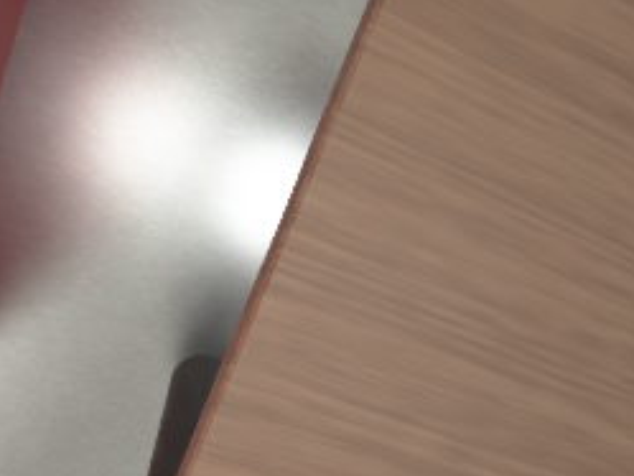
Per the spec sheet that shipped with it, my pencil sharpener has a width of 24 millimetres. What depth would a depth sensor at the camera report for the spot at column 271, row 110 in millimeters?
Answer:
940
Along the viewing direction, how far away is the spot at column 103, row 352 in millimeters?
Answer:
972
